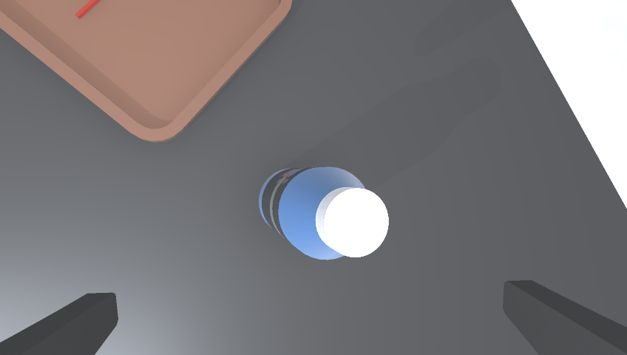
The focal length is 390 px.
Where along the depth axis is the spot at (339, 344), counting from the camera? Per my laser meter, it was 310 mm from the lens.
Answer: 310 mm
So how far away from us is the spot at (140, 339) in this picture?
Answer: 271 mm
